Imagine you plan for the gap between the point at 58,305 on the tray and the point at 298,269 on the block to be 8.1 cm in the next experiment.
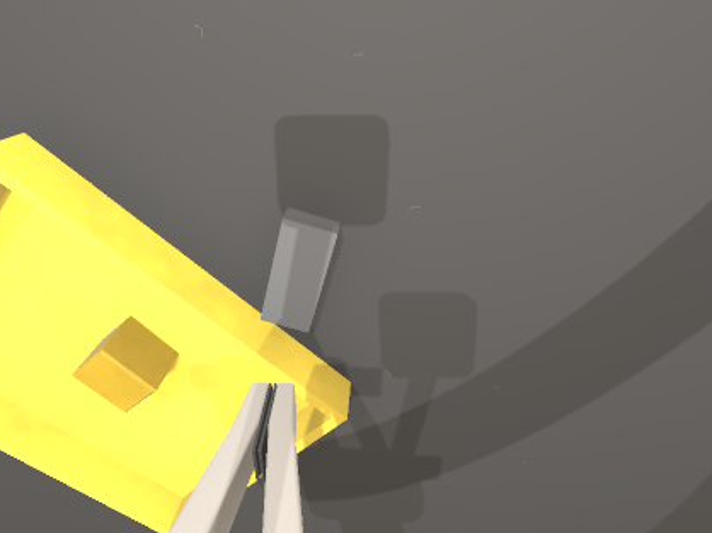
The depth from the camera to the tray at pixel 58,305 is 26.5 cm.
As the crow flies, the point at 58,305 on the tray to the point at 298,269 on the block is 15.2 cm.
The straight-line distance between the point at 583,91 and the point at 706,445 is 25.4 cm.
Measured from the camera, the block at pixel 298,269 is 23 cm away.
